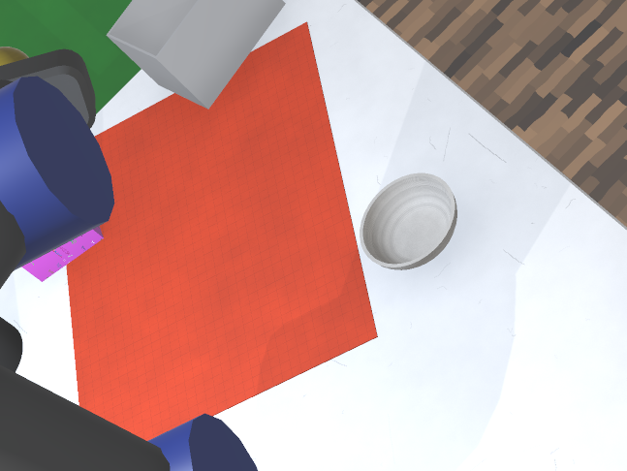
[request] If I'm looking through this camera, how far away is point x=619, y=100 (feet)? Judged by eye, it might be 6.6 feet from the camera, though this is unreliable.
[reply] around 7.2 feet
